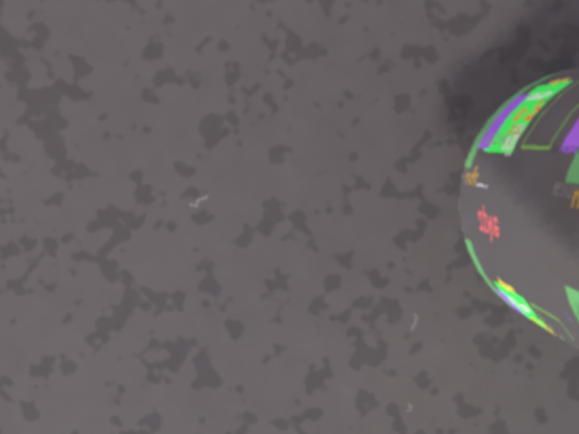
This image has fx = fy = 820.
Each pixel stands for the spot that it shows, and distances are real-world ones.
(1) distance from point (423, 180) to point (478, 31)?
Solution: about 4 cm
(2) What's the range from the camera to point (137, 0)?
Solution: about 20.5 cm
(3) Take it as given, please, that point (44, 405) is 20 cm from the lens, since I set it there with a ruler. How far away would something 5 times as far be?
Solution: 100 cm
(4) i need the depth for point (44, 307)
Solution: about 19.8 cm
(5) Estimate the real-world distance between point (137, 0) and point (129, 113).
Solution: about 2.7 cm
